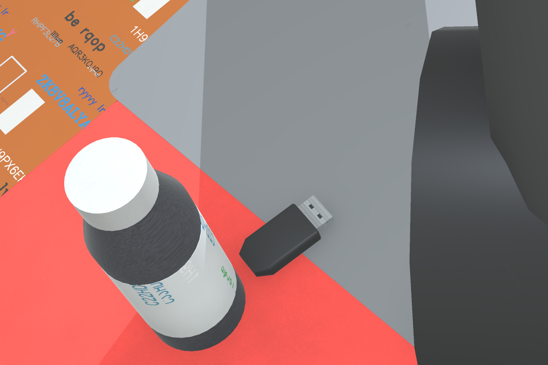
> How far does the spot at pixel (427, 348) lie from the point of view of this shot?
Around 302 millimetres.
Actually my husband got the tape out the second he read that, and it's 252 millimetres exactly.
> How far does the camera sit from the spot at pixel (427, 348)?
252 millimetres.
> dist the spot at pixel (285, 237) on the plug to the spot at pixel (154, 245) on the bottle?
Around 76 millimetres.
